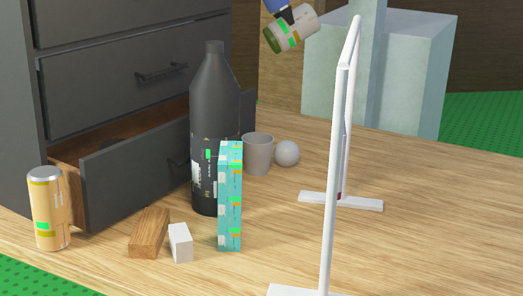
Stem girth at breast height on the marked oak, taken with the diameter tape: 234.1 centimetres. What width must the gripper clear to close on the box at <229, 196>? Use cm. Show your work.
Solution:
Distance from the camera ≈ 92.1 cm
Opposite edges: (218, 196), (241, 196)
Size in pixels = 241 - 218 = 23 px
Focal length ≈ 590 px
Physical size = distance from the camera · size in pixels / focal length = 92.1 · 23 / 590 = 3.6 cm
